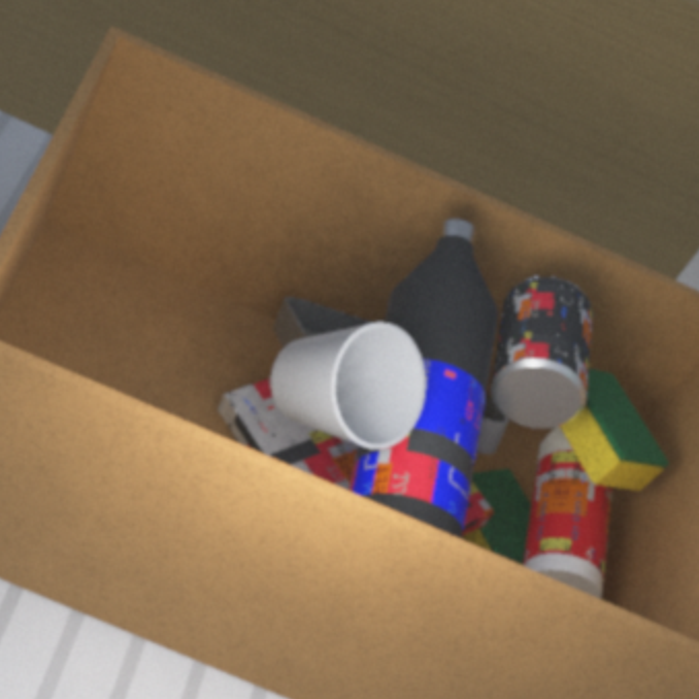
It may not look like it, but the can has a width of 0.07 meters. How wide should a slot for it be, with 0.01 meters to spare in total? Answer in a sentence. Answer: It works out to 0.08 meters.
